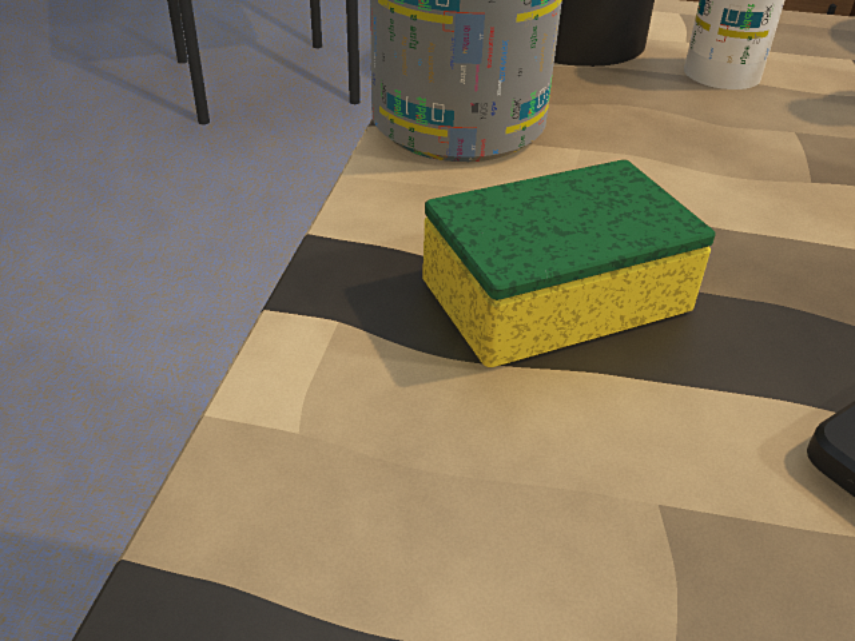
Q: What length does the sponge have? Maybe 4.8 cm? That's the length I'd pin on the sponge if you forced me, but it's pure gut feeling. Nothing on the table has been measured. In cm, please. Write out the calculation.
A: Distance from the camera ≈ 30.3 cm
Endpoints: (432, 289), (710, 227)
Apparent span = √((710 − 432)² + (289 − 227)²) = 285 px
Focal length ≈ 840 px
Real span = distance from the camera × apparent span ÷ focal length = 30.3 × 285 ÷ 840 = 10.3 cm
